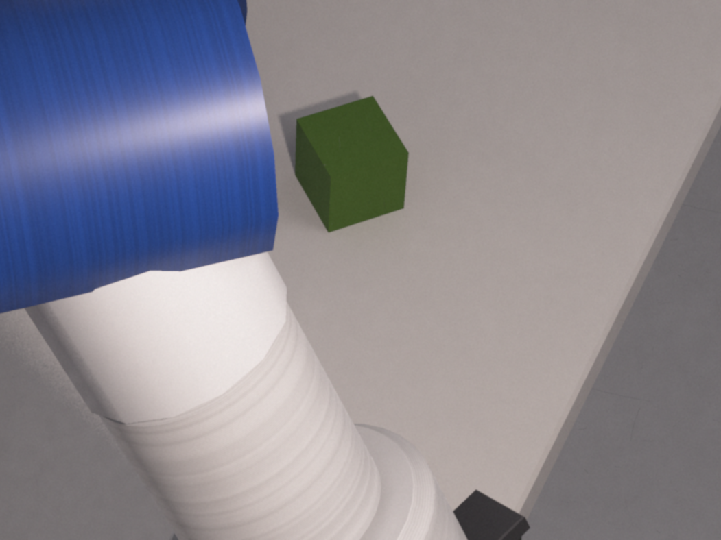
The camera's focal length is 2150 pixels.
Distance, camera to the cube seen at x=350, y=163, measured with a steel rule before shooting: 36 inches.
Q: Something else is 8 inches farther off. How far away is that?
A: That would be 44 inches.
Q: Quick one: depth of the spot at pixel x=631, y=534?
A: 68 inches from the camera.
